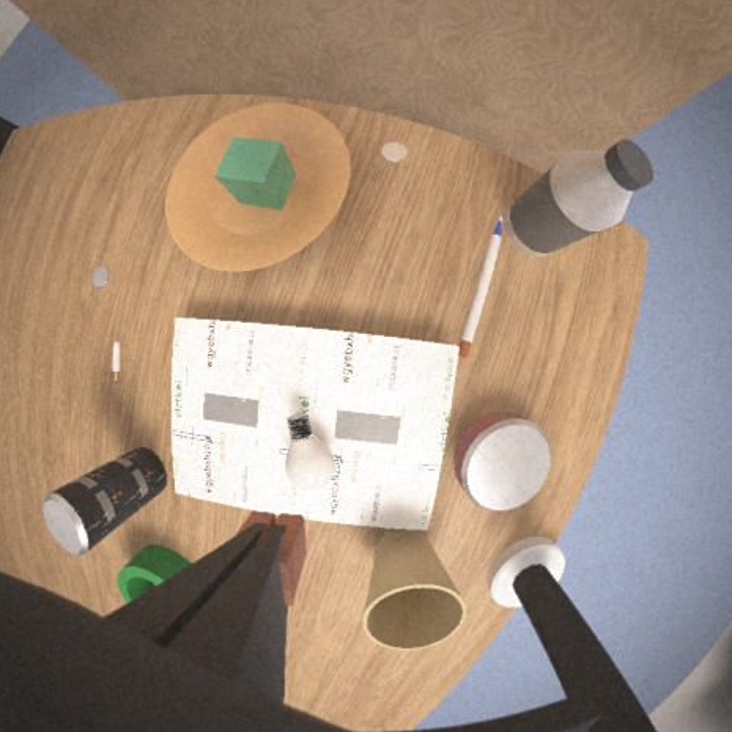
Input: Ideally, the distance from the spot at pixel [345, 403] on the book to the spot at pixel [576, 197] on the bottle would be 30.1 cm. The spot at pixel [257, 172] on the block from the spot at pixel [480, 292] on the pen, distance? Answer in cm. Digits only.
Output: 19.9
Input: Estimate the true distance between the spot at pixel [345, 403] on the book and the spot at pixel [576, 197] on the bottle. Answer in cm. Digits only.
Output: 21.8
